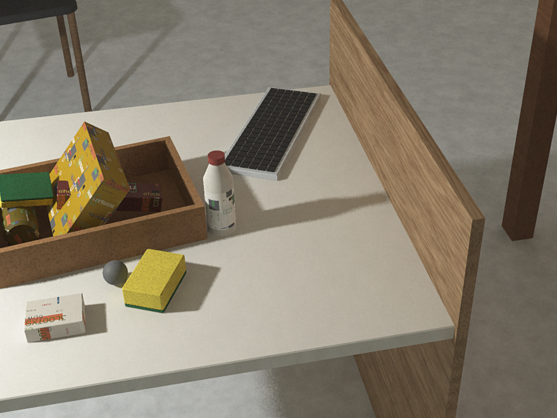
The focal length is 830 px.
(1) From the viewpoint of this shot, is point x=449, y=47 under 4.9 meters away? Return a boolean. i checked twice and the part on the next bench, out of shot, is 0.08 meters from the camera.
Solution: True
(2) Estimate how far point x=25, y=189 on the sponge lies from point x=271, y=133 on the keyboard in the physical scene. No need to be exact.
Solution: 0.5 meters
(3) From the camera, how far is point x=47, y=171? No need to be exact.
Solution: 1.6 meters
